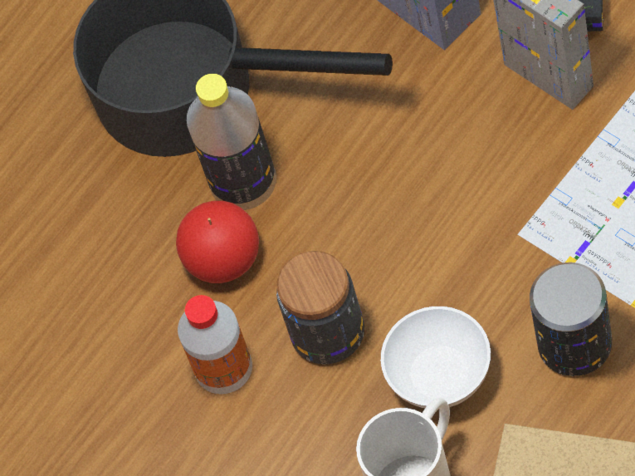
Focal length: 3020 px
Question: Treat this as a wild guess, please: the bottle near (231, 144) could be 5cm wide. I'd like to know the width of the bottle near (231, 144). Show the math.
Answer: Distance ~ 300.7 cm
Opposite edges: (197, 152), (262, 130)
Apparent span = sqrt((262 - 197)**2 + (152 - 130)**2) = 69 px
True span = distance * apparent span / focal length = 300.7 * 69 / 3020 = 6.9 cm
